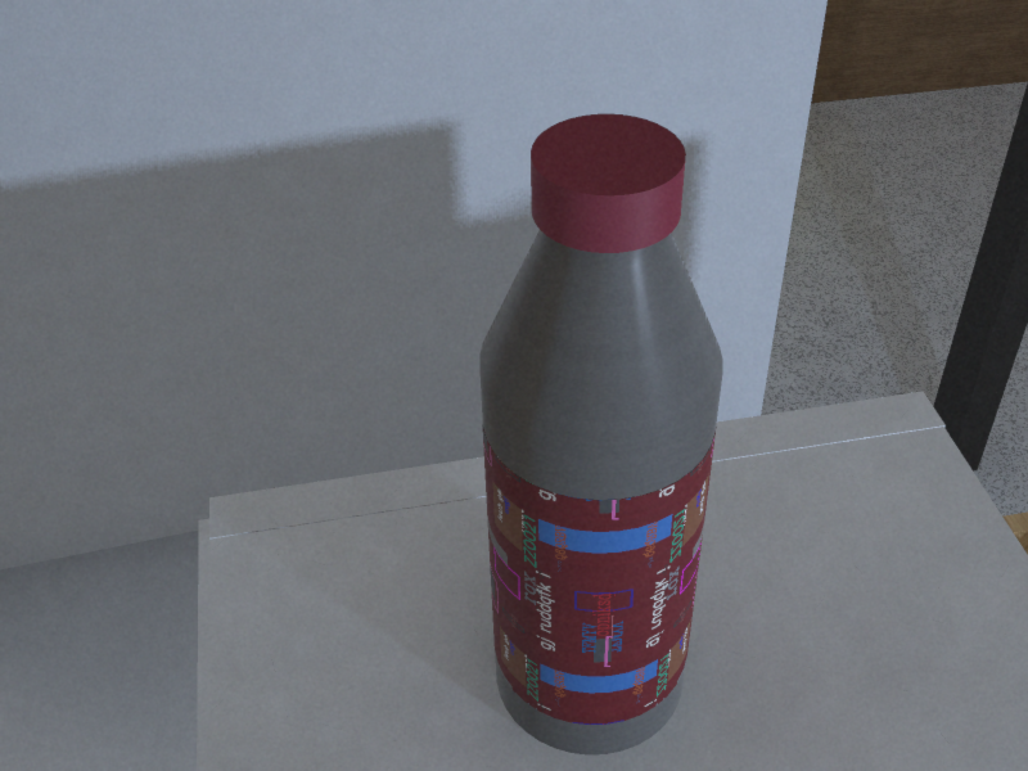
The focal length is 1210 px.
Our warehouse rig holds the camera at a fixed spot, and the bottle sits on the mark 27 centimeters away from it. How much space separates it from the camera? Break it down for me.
Distance ≈ 27.0 cm (from the question)
Answer: 27.0 cm
